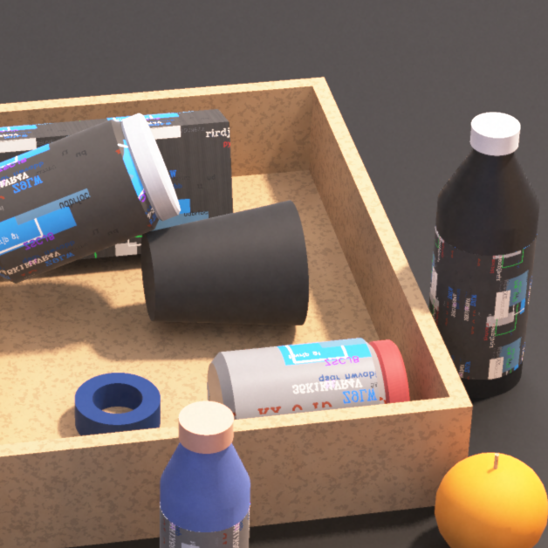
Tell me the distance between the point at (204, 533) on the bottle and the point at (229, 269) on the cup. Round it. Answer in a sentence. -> In the real scene, the point at (204, 533) on the bottle and the point at (229, 269) on the cup are separated by 29 cm, point to point.
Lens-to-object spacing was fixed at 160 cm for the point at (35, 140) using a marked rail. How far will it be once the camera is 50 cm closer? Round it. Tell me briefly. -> Going by the figure you gave, it's 110 cm.
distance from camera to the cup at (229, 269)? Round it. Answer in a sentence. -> In camera coordinates, the cup at (229, 269) has a depth of 154 cm.
